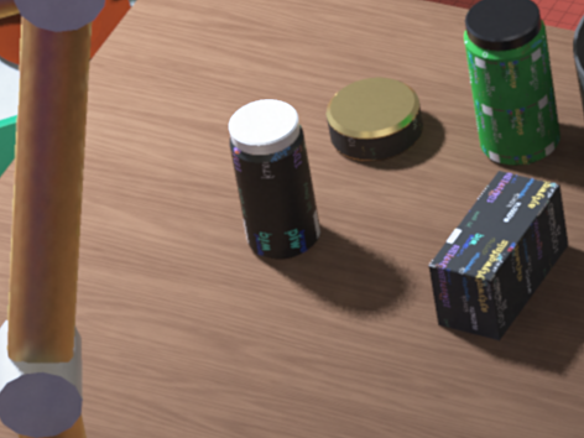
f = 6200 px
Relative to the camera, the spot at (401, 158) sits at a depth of 5.6m.
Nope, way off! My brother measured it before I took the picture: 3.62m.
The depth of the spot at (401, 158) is 3.62m.
